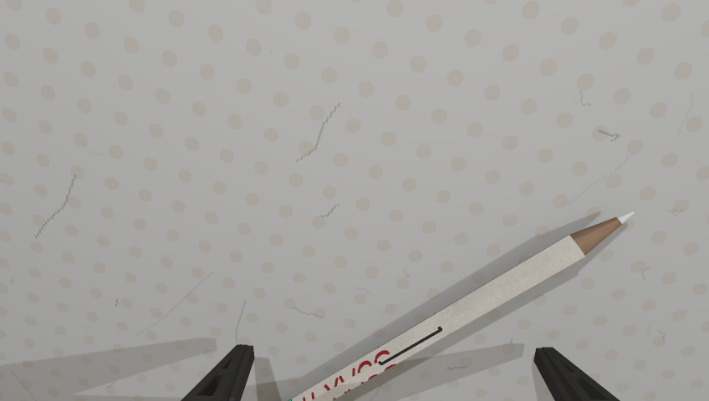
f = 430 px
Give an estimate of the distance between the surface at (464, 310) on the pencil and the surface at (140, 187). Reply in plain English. Estimated: 10 centimeters.
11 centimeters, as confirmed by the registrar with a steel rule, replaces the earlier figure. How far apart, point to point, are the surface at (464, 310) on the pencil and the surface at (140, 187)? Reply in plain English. Straight line: 11 centimeters.
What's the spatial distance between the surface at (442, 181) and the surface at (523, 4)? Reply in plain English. Straight line: 5 centimeters.
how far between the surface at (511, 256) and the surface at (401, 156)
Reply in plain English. Straight line: 5 centimeters.
